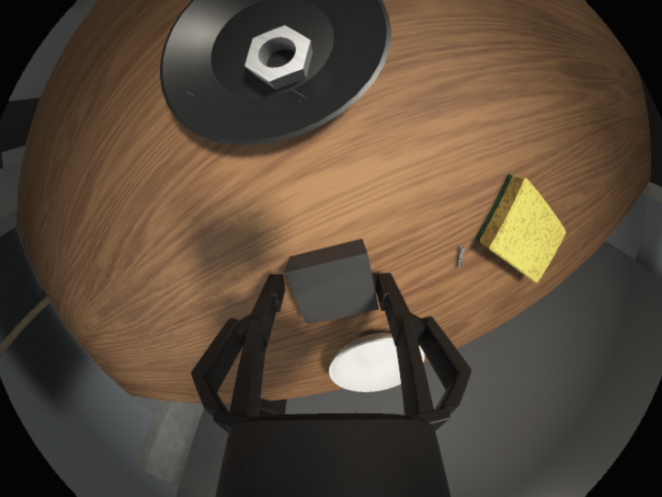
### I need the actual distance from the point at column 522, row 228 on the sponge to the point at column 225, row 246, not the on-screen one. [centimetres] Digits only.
26.5

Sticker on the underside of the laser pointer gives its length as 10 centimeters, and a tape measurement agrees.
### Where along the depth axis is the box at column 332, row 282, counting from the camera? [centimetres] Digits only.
16

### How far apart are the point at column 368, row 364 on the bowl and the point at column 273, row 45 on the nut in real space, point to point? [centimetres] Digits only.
32.2

